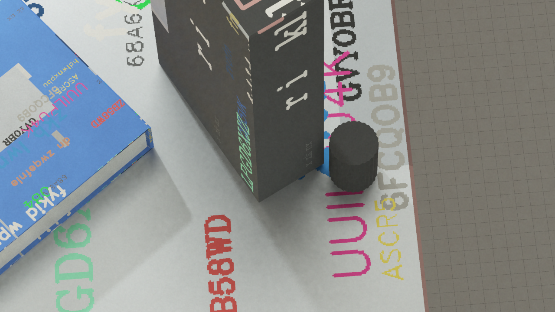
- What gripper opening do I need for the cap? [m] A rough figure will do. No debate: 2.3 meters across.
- I think there's been a mix-up: it looks like 0.02 meters, not 2.3 meters.
